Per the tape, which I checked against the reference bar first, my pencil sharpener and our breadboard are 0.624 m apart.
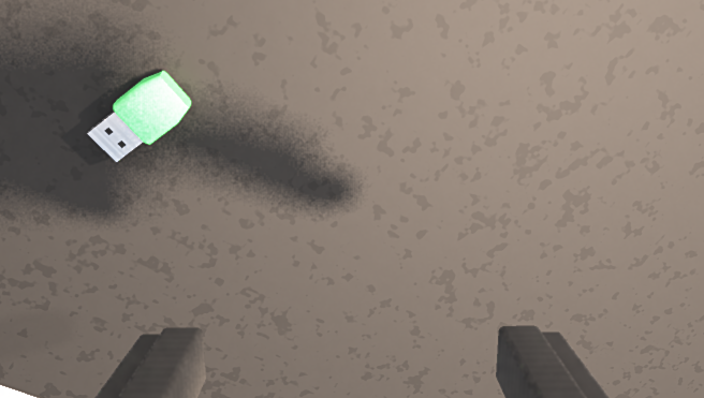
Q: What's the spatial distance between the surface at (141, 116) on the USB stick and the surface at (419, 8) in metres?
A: roughly 0.088 m
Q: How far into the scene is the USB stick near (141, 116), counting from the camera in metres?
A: Roughly 0.18 m from the viewpoint.
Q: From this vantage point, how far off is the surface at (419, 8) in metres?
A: Approximately 0.184 m.
